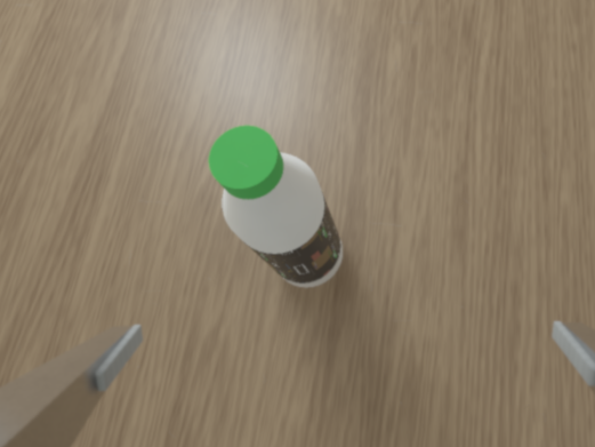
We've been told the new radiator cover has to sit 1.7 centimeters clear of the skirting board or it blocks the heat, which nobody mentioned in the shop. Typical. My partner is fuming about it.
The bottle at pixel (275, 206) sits 23.1 centimeters from the camera.
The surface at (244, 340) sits 35.4 centimeters from the camera.
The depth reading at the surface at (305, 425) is 32.8 centimeters.
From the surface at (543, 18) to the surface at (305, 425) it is 37 centimeters.
